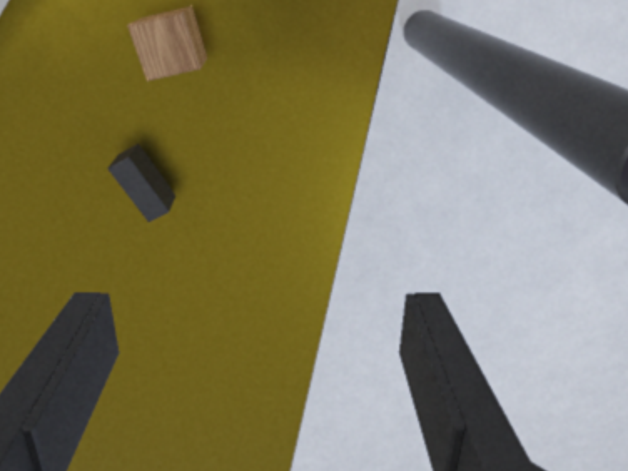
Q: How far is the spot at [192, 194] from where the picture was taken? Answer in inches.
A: 16.7 inches
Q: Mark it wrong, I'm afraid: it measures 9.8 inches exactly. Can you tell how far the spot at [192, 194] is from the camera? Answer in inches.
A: 9.8 inches
